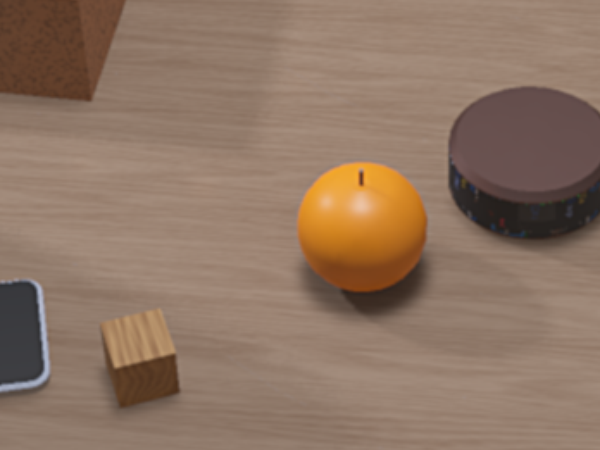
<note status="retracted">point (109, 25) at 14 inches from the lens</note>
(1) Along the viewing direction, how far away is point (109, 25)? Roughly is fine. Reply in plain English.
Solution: It's about 53 inches away.
